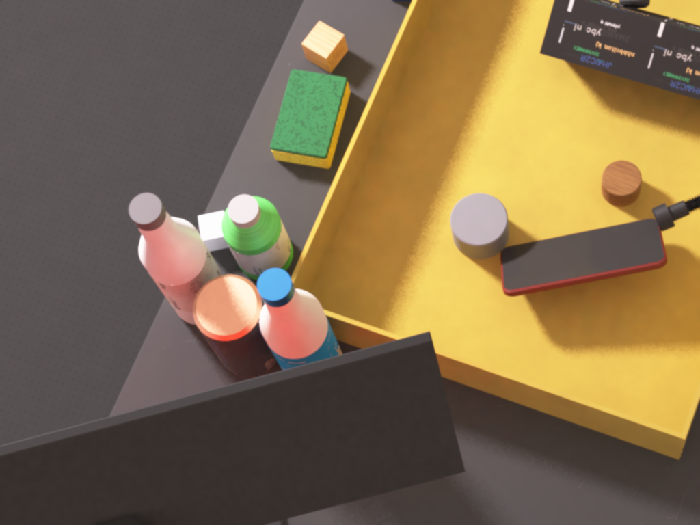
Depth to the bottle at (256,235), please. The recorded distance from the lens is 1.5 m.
1.5 m
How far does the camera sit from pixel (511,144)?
1.6 m
